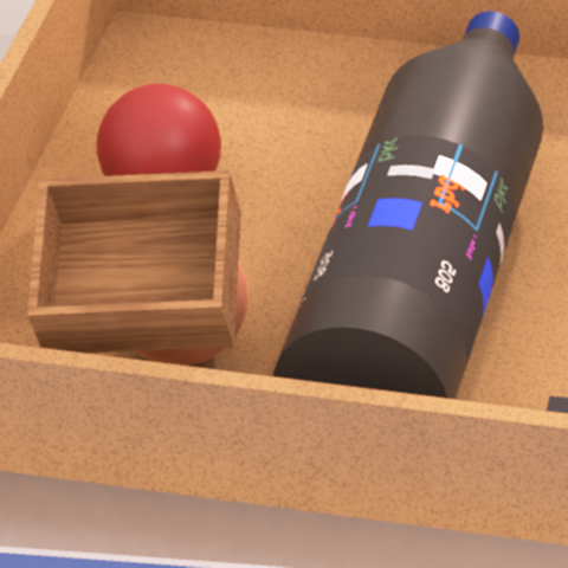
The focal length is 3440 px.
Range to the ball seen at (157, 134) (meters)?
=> 1.81 m
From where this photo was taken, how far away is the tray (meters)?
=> 1.71 m
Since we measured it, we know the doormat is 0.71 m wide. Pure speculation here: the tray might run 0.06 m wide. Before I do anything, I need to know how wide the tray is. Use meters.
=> 0.1 m
